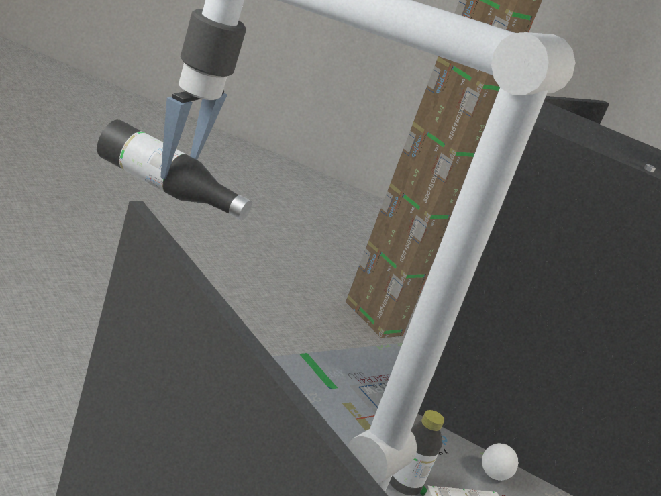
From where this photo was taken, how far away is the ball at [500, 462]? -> That's 4.6 feet.
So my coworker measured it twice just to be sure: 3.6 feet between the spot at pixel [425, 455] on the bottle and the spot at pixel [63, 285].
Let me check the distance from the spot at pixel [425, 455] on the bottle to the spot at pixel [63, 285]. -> It comes to 3.6 feet.
